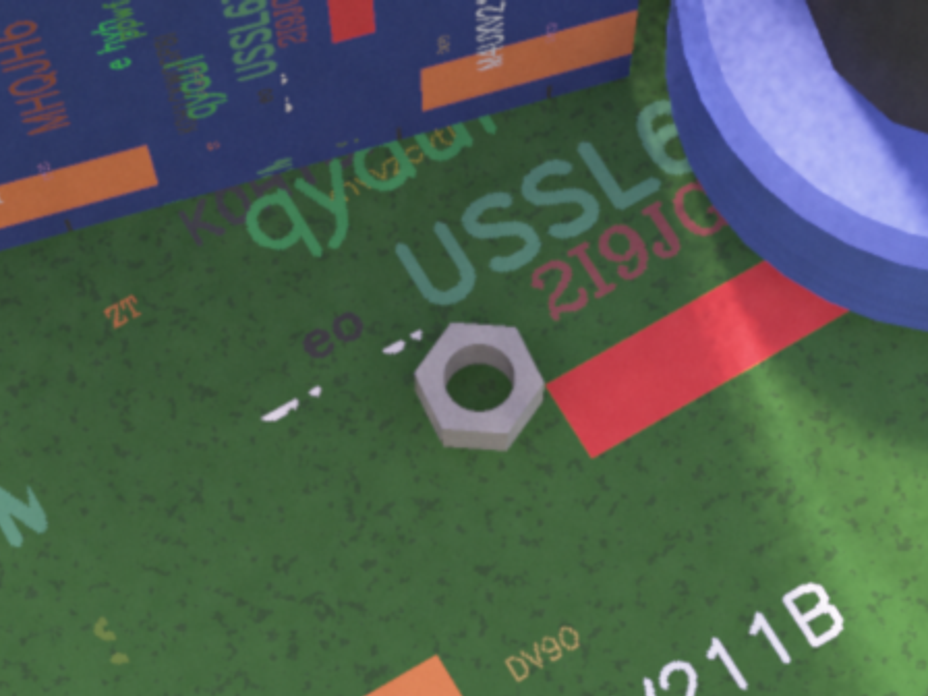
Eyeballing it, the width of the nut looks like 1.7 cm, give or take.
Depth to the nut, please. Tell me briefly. That's 46 cm.
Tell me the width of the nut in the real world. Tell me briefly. Probably around 2.2 cm.
